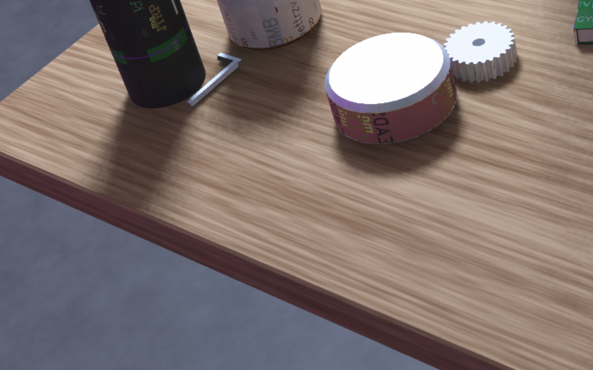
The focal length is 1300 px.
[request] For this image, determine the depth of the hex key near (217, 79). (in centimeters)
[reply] 95
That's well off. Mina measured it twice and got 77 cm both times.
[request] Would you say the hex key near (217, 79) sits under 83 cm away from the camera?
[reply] Yes.
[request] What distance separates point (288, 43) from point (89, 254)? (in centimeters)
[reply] 85
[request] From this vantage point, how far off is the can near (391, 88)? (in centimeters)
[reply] 68
